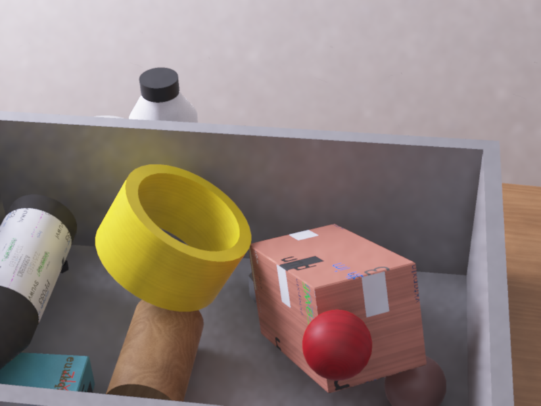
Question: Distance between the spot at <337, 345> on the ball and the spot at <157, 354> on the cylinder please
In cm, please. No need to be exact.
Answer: It comes to 14 centimetres.

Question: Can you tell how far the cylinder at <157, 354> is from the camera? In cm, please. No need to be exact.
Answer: Close to 63 centimetres.

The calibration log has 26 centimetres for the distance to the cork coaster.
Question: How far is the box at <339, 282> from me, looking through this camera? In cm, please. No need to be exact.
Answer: Estimated at 58 centimetres.

